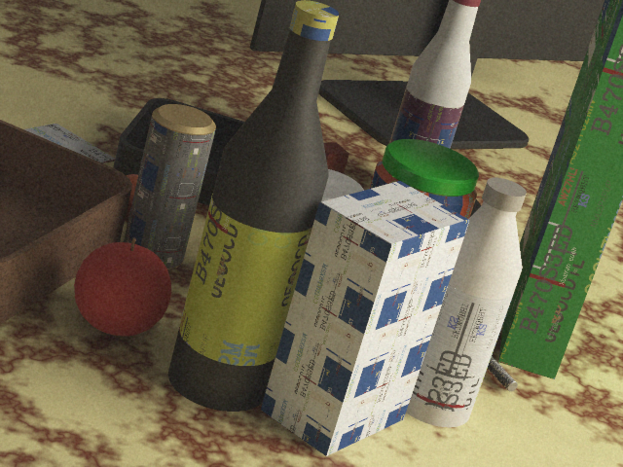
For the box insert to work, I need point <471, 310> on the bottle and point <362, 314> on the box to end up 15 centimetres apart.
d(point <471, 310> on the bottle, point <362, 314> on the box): 12 centimetres
